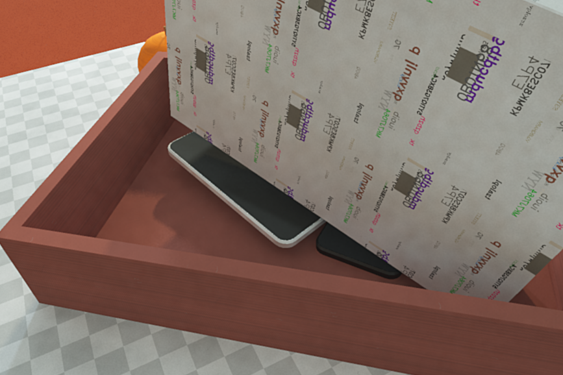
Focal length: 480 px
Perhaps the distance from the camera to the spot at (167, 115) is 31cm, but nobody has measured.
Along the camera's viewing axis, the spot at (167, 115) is 51cm out.
